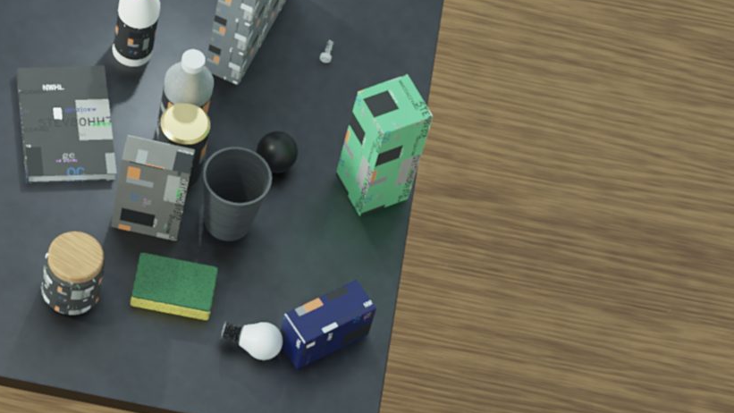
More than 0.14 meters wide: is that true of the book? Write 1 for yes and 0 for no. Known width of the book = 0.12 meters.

0

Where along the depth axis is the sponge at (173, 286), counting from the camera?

4.1 meters.

